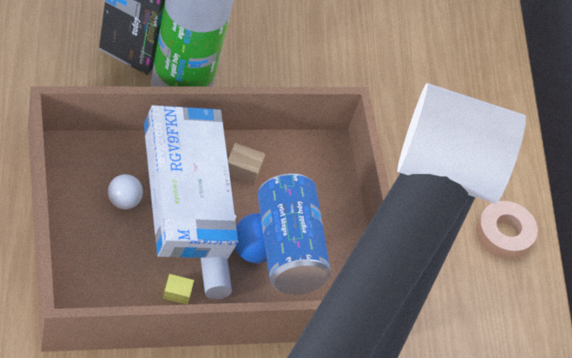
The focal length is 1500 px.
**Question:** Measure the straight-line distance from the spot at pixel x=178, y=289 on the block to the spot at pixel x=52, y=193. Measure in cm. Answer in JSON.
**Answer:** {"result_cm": 19.2}

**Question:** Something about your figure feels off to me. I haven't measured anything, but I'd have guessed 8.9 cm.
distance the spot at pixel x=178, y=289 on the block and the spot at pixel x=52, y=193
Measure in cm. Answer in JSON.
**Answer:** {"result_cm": 19.2}

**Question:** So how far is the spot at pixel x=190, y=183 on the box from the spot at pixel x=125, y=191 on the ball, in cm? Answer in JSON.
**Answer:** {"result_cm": 7.9}

